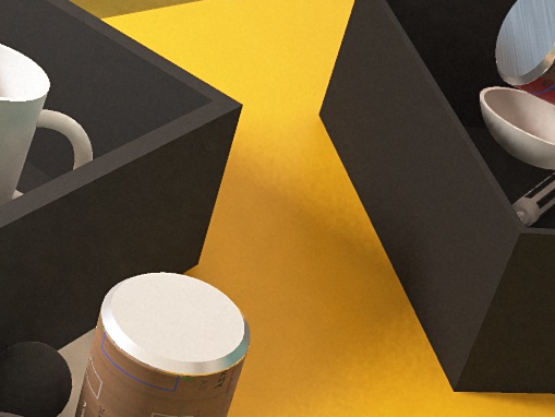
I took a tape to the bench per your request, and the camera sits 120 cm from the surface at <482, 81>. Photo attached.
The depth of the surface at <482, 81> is 120 cm.
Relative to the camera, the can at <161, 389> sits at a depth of 73.9 cm.
